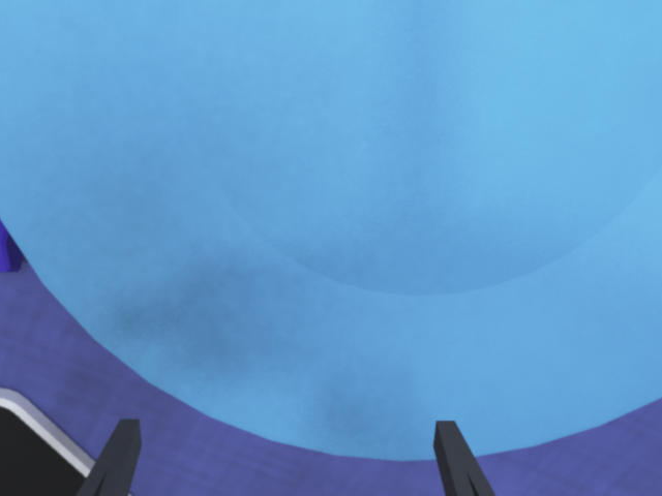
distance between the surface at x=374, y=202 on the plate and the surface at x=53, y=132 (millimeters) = 93
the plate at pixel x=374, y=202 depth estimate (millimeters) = 217
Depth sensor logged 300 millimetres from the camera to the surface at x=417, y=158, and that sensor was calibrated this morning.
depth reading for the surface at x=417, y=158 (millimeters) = 300
